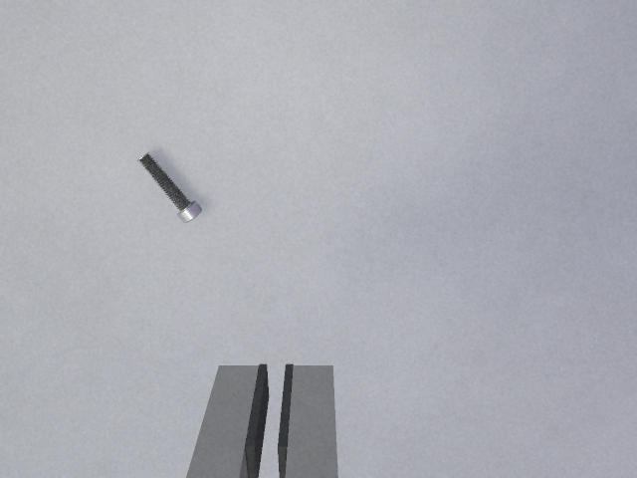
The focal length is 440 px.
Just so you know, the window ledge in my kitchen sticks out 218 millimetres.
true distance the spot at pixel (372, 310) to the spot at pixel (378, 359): 25 millimetres
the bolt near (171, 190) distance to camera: 142 millimetres
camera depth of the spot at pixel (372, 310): 169 millimetres
